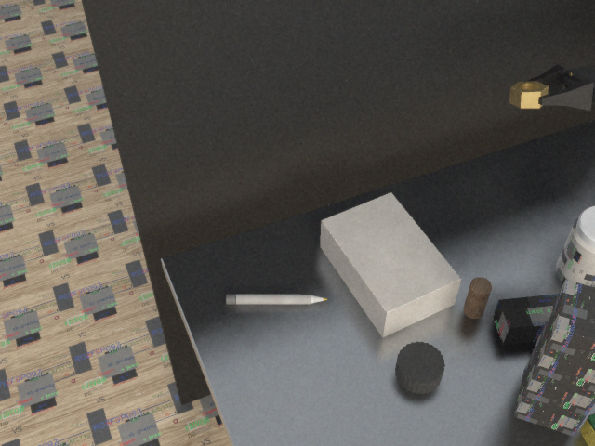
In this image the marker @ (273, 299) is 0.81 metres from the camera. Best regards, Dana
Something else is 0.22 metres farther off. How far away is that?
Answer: 1.03 metres.
